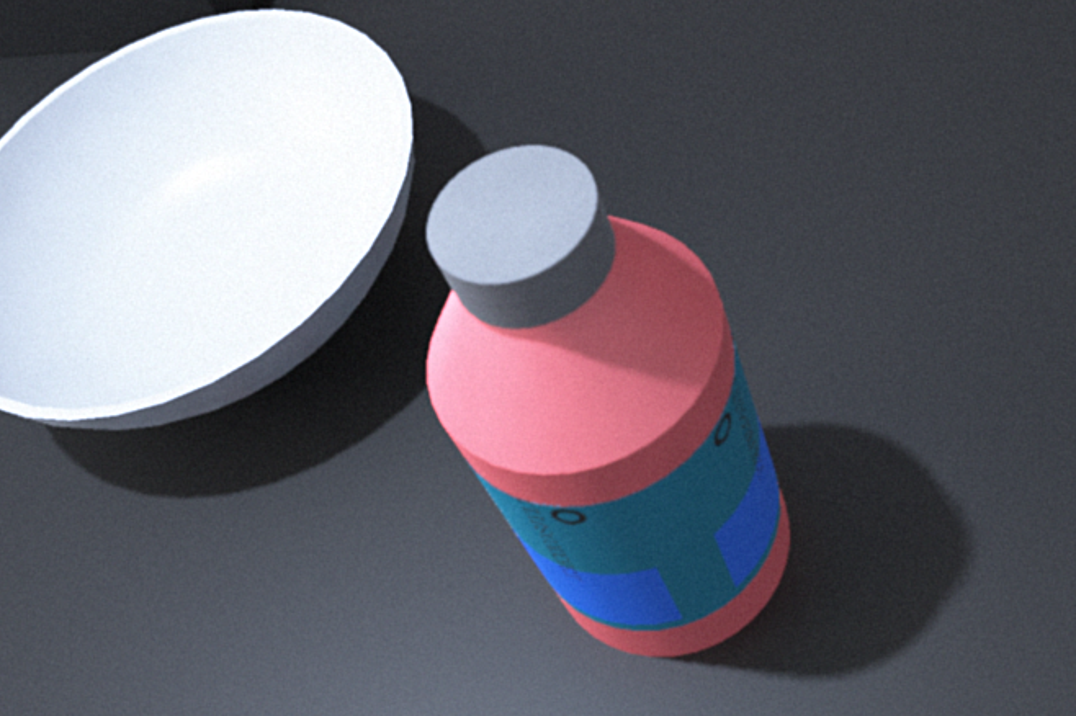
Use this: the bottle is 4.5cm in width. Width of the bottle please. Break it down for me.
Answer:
True span = 4.5 cm, as given
There's nothing to calculate: the width is 4.5 cm.
